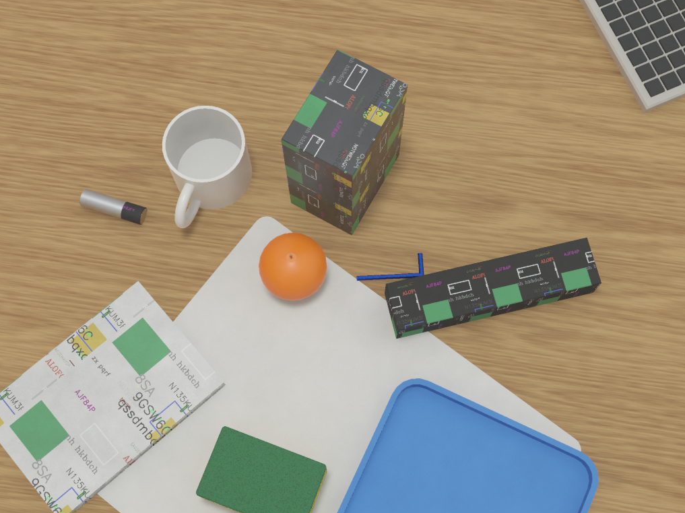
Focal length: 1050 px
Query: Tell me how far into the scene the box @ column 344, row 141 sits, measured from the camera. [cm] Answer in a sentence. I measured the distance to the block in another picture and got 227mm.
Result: The depth is 90.2 centimetres.
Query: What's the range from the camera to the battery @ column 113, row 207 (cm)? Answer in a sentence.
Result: Its depth is about 104.2 centimetres.
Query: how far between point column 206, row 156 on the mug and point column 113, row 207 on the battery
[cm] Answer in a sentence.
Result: My estimate is 10.8 centimetres.
